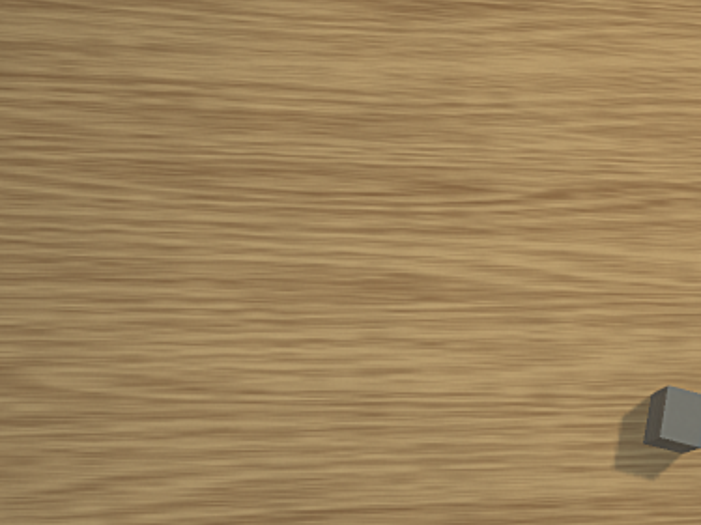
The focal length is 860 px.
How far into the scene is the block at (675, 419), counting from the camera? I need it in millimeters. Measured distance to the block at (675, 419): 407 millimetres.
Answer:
407 mm
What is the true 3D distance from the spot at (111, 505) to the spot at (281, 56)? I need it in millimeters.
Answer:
251 mm
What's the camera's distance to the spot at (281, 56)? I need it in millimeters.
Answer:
495 mm
